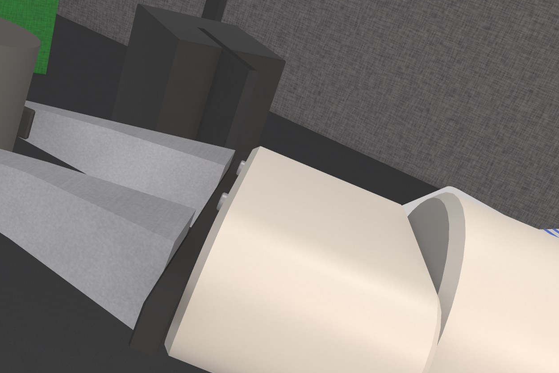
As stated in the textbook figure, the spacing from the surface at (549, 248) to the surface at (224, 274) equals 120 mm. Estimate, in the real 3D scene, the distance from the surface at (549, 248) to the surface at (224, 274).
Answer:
120 mm.
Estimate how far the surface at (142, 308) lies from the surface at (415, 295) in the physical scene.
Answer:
82 mm.
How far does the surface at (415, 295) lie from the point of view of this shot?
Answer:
177 mm.
